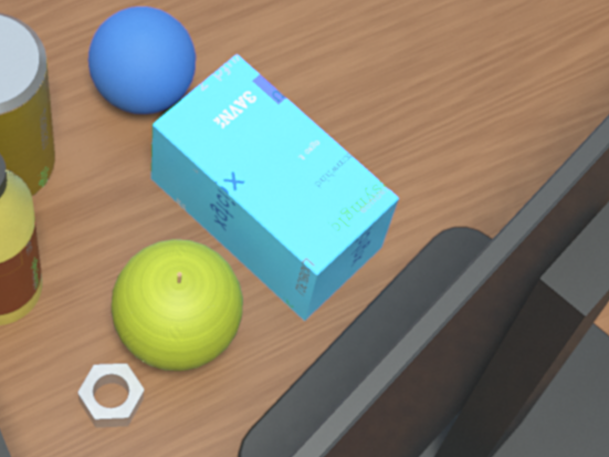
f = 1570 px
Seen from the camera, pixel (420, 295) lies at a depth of 95.5cm.
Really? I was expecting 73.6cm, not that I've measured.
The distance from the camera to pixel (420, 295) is 95.5cm.
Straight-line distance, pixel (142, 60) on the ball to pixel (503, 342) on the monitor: 32.2cm.
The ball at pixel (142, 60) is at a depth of 94.4cm.
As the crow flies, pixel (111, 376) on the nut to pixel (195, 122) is 15.5cm.
